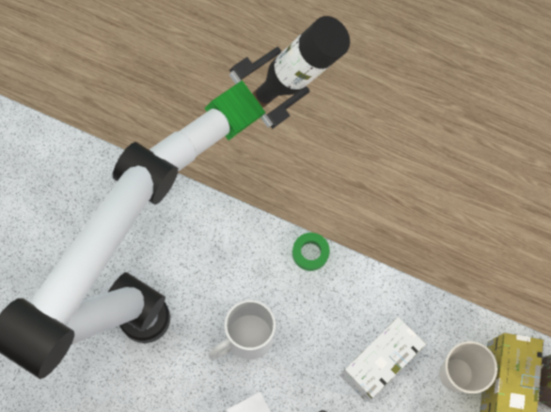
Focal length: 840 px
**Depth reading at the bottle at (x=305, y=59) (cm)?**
around 117.1 cm

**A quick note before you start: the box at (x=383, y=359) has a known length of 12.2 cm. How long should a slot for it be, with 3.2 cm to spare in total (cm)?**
15.4 cm

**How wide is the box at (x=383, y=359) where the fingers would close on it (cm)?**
around 5.7 cm

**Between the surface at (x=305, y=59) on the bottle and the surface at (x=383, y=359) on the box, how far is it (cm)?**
around 44.3 cm

